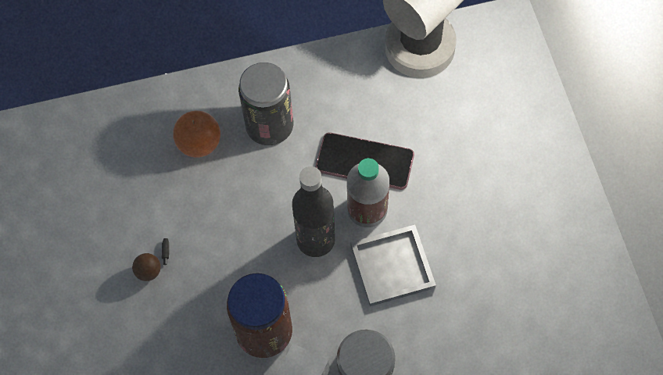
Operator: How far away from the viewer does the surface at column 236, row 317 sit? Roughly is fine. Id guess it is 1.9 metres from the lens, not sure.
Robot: Approximately 1.5 metres.
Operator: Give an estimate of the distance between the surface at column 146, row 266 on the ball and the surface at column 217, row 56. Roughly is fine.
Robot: It comes to 1 metre.
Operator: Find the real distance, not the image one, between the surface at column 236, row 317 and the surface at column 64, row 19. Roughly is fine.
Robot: I'd say 1.4 metres.
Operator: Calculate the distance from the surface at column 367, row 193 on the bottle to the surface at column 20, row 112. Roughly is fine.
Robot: Roughly 0.6 metres.
